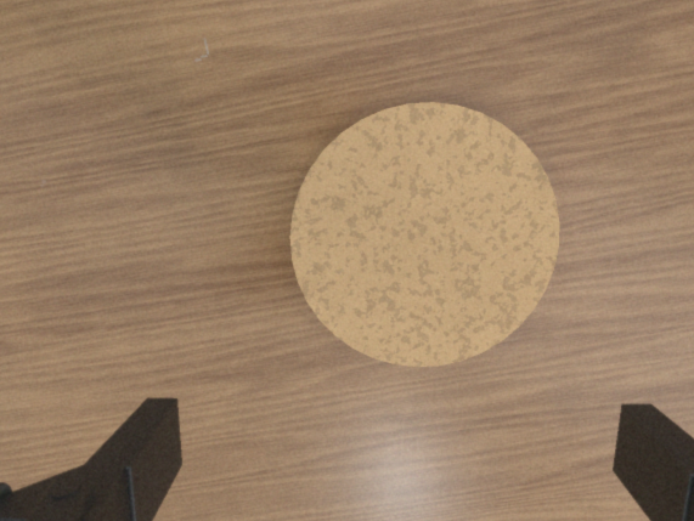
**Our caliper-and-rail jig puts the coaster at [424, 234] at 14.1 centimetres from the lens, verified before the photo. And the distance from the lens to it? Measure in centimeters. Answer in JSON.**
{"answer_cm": 14.1}

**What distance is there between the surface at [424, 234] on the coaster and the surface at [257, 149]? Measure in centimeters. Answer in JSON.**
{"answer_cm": 5.1}

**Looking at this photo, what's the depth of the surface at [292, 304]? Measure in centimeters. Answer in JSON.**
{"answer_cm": 14.9}

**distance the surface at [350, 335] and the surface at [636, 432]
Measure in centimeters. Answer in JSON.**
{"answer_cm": 7.7}

